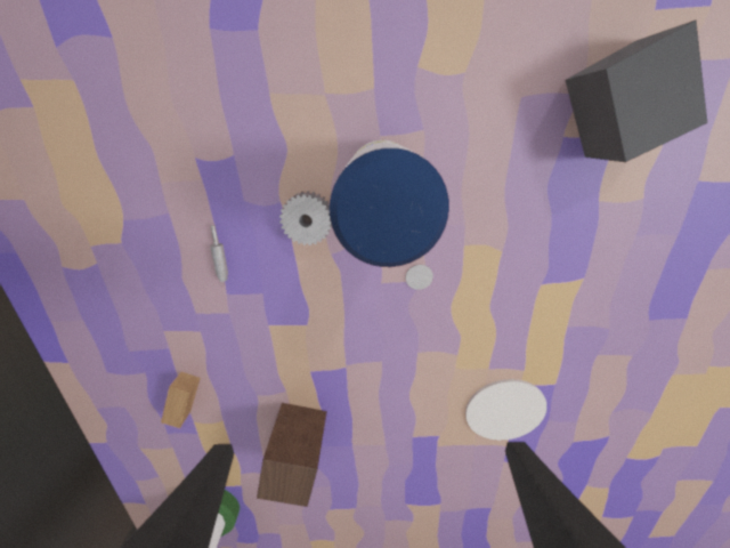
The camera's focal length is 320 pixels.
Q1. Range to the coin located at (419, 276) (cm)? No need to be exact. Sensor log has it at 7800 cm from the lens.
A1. About 29 cm, going by the photo. Is 7800 cm a typo?

